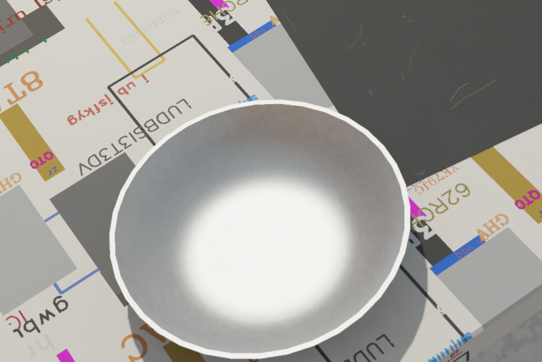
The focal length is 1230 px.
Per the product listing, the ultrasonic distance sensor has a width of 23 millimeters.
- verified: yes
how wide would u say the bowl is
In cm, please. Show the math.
Depth ≈ 70.3 cm
Endpoints: (124, 294), (395, 163)
Span in the image = sqrt((395 - 124)^2 + (294 - 163)^2) = 301 px
True span = depth * span in the image / focal length = 70.3 * 301 / 1230 = 17.2 cm
